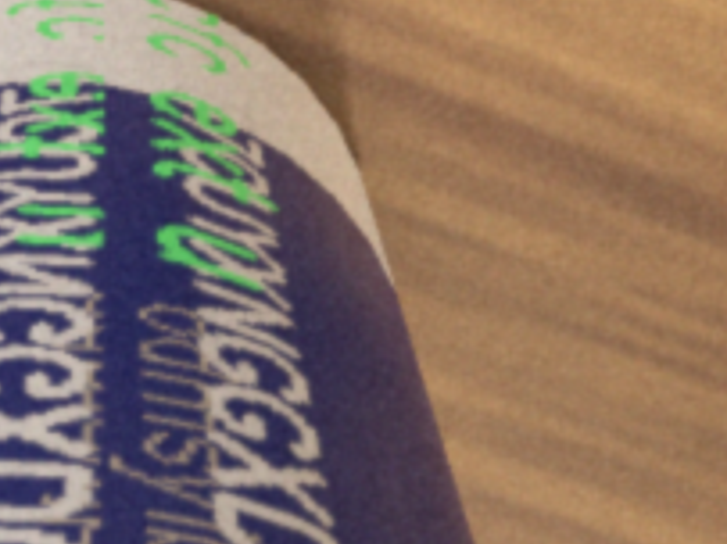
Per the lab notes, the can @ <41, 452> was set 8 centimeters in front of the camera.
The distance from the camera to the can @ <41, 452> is 8 centimeters.
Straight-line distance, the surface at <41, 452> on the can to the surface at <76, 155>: 3 centimeters.
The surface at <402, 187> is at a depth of 16 centimeters.
